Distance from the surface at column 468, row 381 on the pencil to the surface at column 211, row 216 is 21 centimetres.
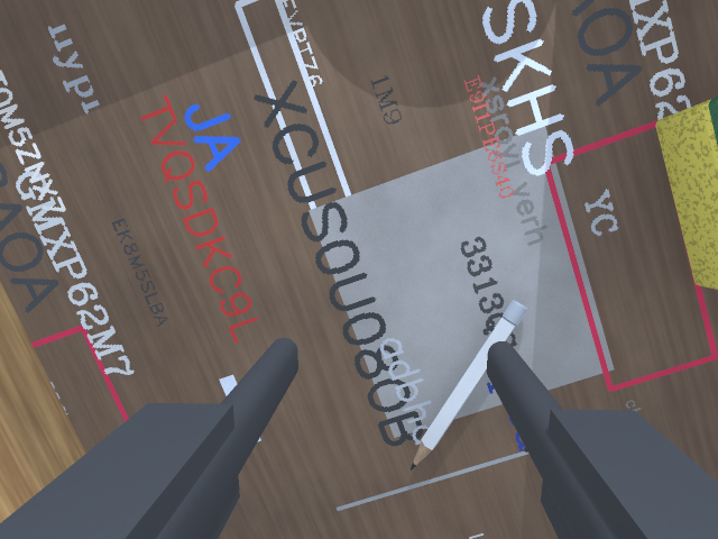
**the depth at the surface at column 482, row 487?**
25.8 centimetres

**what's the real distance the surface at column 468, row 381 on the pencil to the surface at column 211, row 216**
21 centimetres

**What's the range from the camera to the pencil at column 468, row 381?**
23.7 centimetres

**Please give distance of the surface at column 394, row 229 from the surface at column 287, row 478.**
20.5 centimetres

